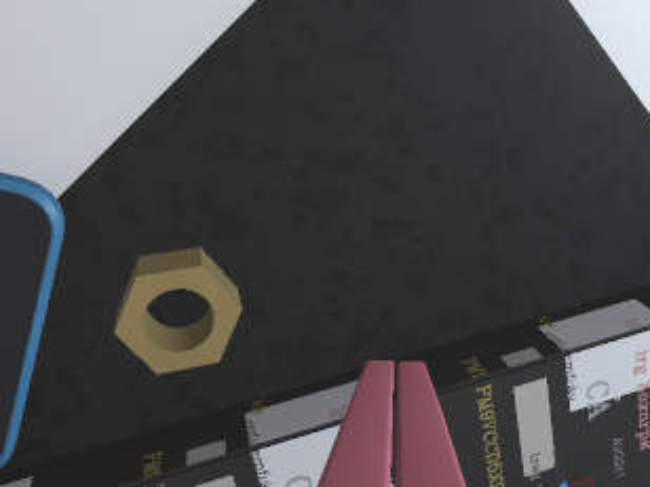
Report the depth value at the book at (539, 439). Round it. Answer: 20cm
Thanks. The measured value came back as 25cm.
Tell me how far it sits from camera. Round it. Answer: 25cm
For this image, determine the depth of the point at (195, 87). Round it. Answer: 22cm
